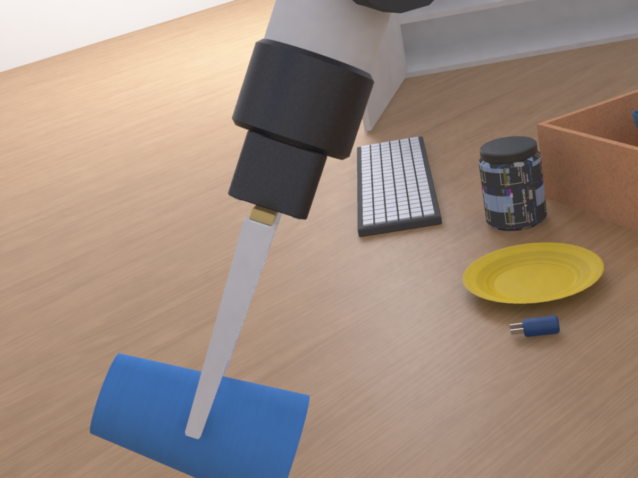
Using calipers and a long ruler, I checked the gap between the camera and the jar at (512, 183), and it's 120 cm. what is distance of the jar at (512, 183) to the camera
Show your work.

Depth = 120.0 cm (given)
There's nothing to calculate: the depth is 120.0 cm.
